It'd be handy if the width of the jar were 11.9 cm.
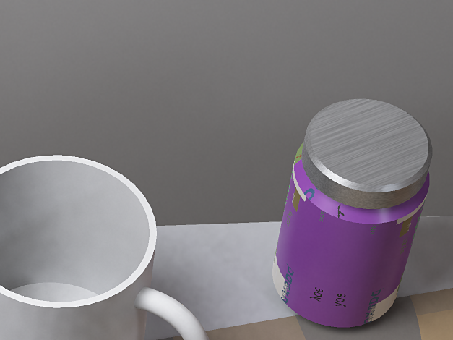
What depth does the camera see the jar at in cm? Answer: 77.7 cm
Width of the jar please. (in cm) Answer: 5.9 cm
